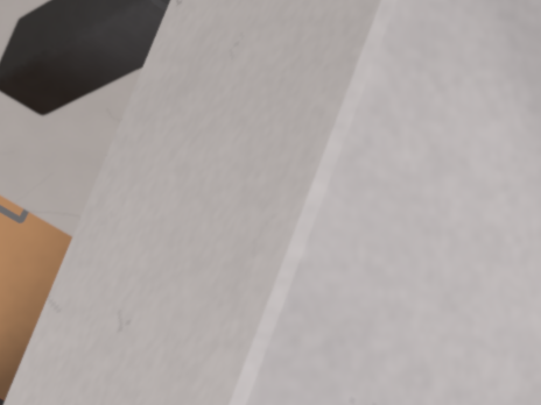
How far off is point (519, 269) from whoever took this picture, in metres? 0.132 m
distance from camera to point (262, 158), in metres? 0.133 m
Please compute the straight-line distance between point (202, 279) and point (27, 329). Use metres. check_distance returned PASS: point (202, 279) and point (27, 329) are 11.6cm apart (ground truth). 0.116 m
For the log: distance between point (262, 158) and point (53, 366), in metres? 0.021 m
